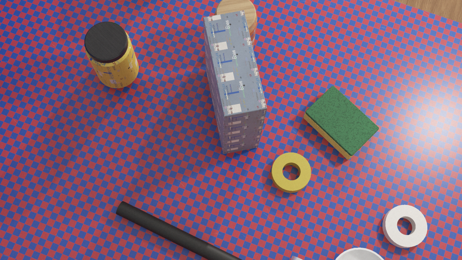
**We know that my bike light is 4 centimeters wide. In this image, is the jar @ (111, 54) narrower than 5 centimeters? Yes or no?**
No.

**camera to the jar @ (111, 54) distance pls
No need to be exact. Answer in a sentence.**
That's 95 centimeters.

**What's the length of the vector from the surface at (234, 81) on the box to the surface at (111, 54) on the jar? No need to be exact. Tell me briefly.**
Close to 23 centimeters.

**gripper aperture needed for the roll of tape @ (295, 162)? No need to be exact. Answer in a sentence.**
I'd say 7 centimeters.

